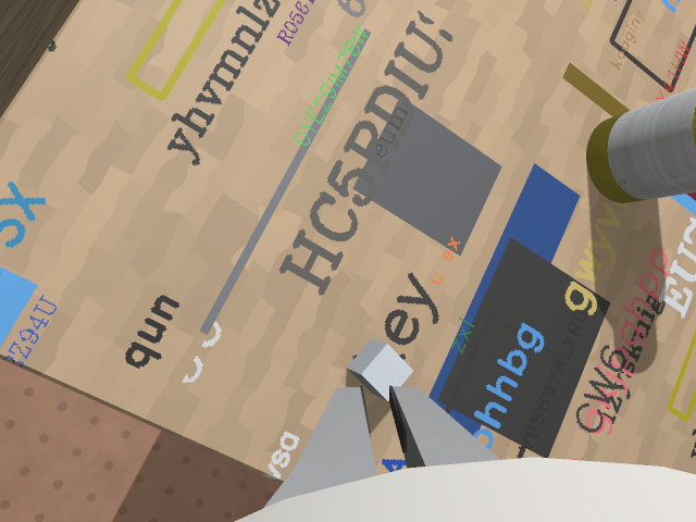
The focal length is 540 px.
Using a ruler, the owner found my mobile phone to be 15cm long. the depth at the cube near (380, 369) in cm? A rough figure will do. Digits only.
24
